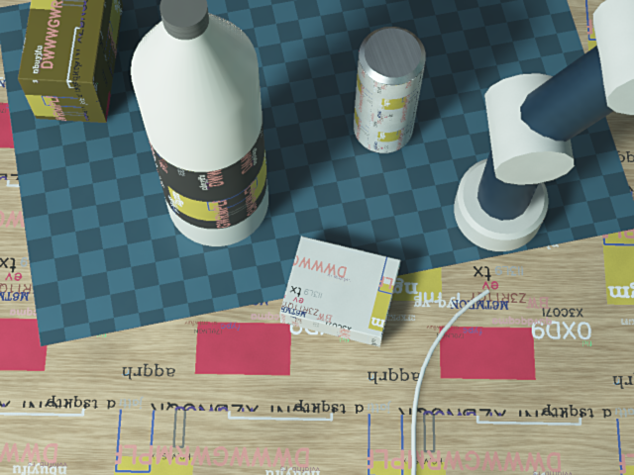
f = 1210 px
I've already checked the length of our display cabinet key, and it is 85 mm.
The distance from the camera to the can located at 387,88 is 954 mm.
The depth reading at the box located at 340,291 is 994 mm.
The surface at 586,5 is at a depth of 1128 mm.
